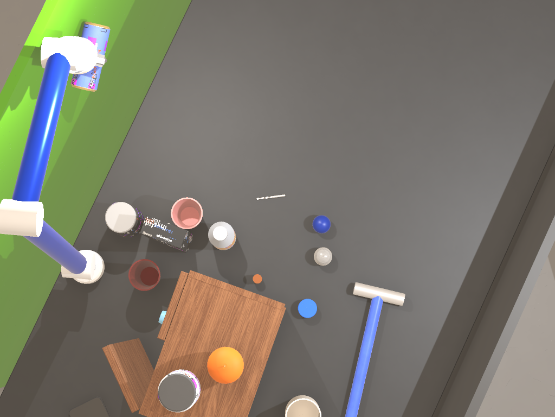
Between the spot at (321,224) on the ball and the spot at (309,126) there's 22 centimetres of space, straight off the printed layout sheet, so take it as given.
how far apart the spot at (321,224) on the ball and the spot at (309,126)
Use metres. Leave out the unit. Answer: 0.22
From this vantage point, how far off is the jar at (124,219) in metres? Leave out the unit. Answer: 2.39
